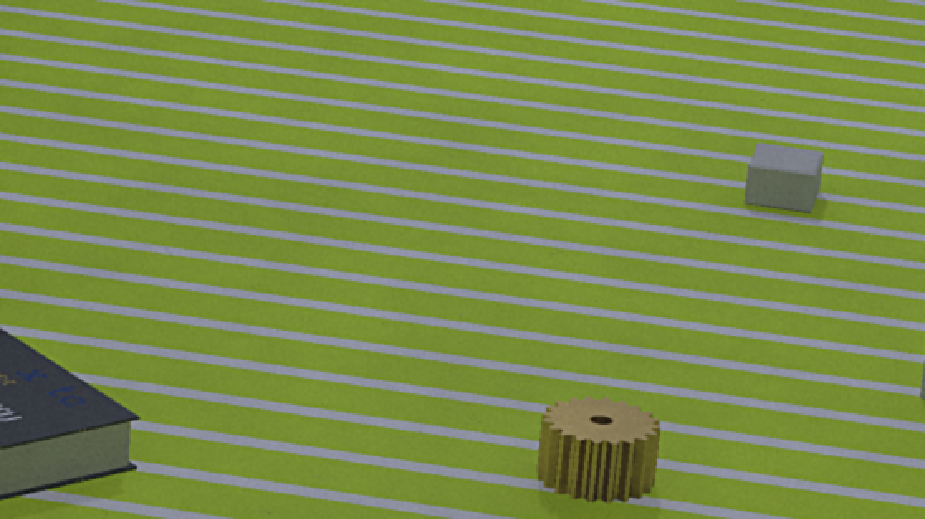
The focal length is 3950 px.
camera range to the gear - 115 centimeters
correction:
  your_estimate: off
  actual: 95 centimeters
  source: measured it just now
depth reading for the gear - 95 centimeters
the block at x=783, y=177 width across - 2 centimeters
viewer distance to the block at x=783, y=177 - 116 centimeters
